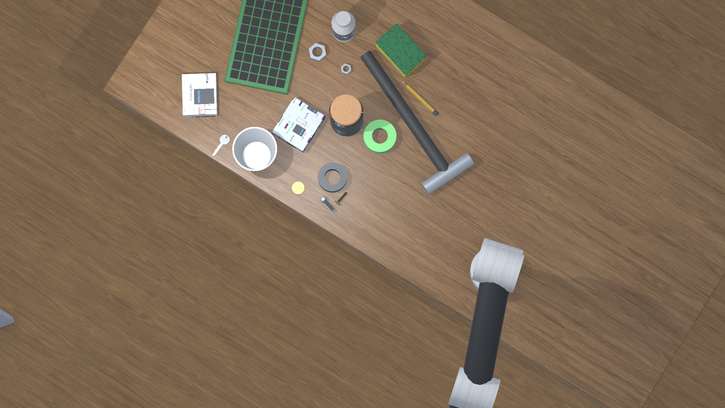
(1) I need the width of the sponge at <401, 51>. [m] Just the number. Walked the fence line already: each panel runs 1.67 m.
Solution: 0.06
